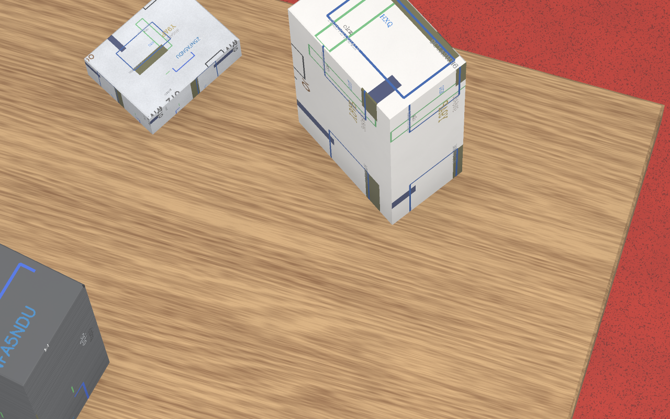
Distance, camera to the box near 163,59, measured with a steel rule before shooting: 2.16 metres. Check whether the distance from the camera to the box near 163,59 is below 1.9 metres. no
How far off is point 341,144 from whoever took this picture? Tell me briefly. It's 2.1 metres away.
